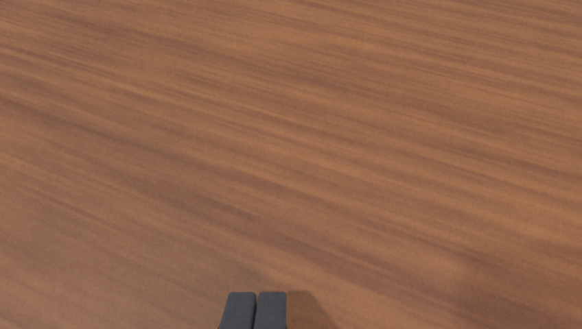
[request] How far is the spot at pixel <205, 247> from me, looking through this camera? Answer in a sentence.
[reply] The camera depth at the spot at pixel <205, 247> is 150 millimeters.
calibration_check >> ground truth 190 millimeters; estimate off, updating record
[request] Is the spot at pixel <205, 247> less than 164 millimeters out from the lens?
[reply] No
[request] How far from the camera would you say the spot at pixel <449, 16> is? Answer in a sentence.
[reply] Measured from the camera, the spot at pixel <449, 16> is 300 millimeters away.
